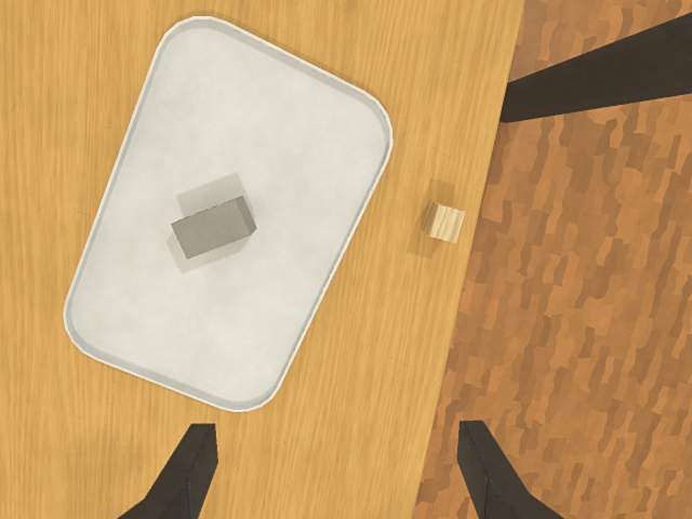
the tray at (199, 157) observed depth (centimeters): 39
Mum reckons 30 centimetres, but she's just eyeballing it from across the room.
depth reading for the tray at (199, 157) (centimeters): 39
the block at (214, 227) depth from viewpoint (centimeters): 36.9
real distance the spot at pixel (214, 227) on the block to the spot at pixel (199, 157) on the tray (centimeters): 6.6
